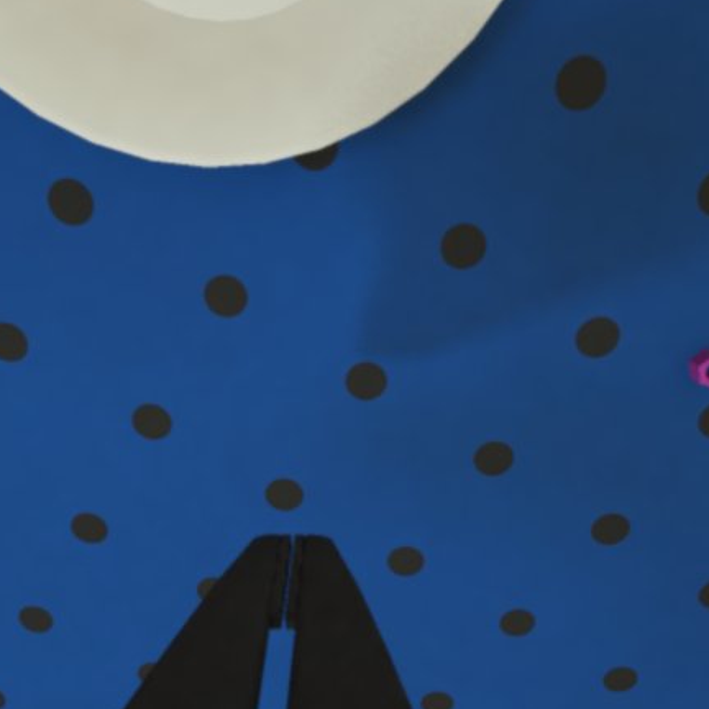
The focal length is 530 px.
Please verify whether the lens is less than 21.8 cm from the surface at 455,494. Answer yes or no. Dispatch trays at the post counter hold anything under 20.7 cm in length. Yes.
